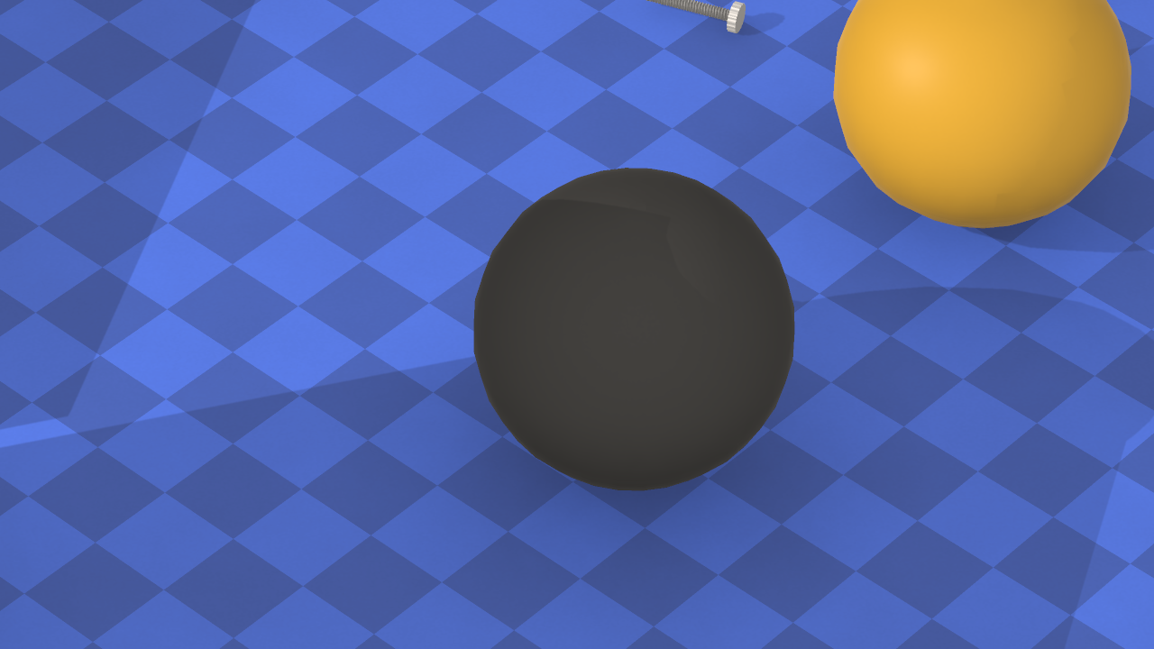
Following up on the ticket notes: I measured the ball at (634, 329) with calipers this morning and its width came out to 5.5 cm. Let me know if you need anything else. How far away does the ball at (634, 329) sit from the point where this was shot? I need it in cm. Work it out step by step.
True span = 5.5 cm (given)
Edge pixels: (473, 329), (793, 329)
Span in pixels = 793 - 473 = 320 px
Focal length ≈ 5010 px
Depth = focal length × true span / span in pixels = 5010 × 5.5 / 320 = 86.1 cm
